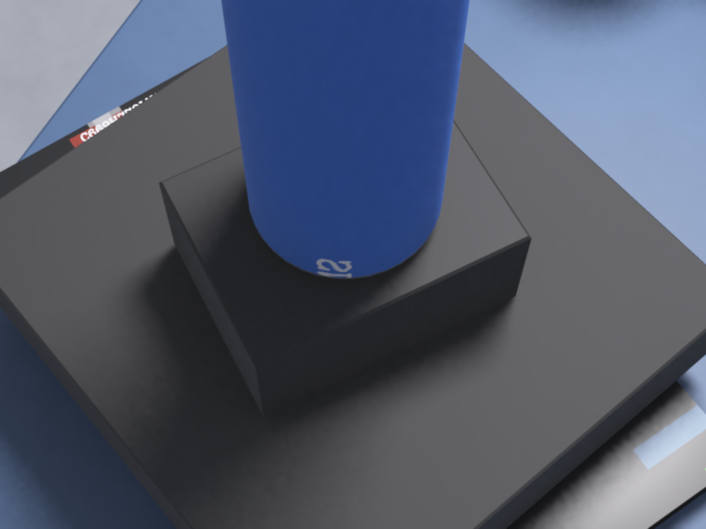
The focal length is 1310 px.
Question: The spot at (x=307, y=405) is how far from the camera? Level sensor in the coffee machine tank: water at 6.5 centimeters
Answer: roughly 37.7 centimeters

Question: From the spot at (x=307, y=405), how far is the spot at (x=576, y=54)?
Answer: roughly 19.6 centimeters

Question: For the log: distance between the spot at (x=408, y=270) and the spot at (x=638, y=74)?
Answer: roughly 18.4 centimeters

